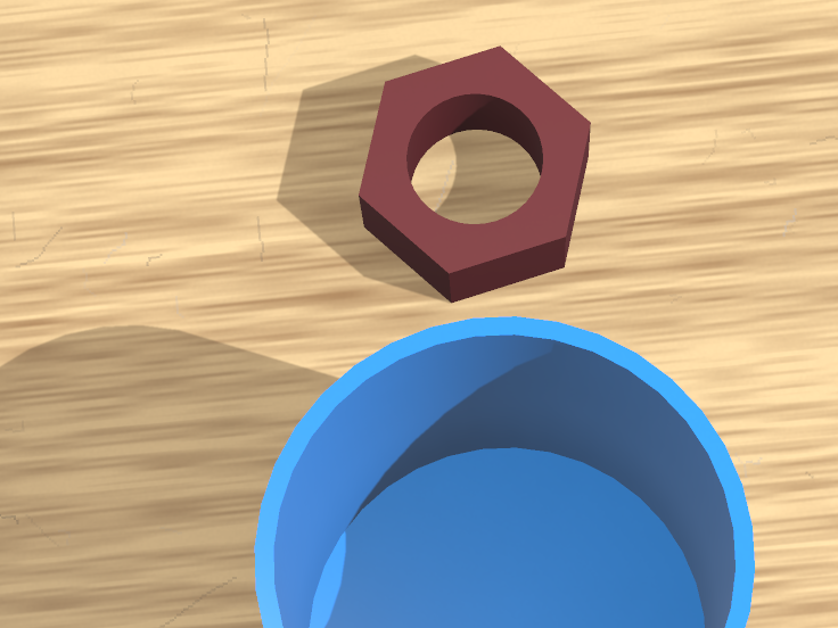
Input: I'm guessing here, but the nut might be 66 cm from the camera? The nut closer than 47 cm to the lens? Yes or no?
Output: no
